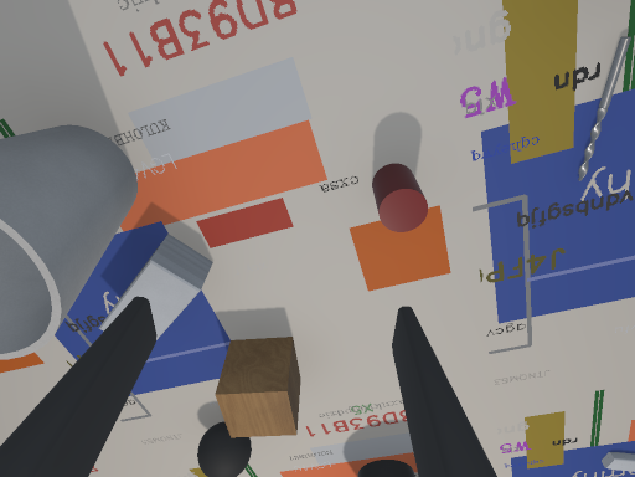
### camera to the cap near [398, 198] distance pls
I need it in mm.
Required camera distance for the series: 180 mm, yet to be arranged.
170 mm, roughly.

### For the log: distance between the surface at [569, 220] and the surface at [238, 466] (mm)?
Roughly 269 mm.

